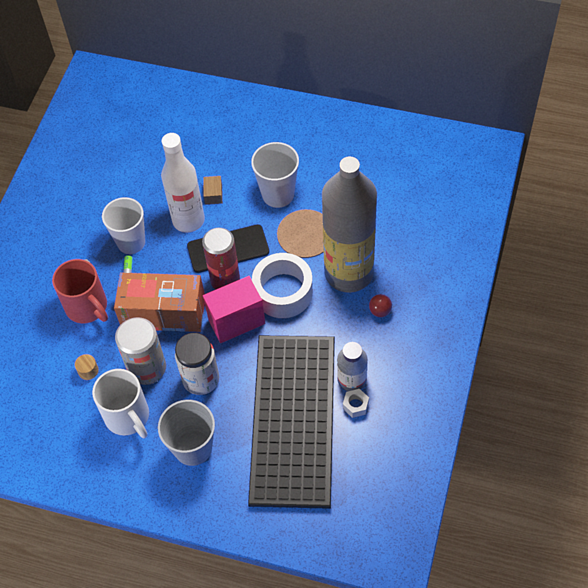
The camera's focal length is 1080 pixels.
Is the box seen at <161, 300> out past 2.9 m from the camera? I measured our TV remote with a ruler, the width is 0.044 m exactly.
No

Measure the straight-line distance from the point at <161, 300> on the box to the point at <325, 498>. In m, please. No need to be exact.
Roughly 0.4 m in a straight line.

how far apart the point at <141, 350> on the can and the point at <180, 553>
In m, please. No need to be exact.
Somewhere around 1 m.

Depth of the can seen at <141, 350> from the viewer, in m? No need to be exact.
I'd estimate 1.7 m.

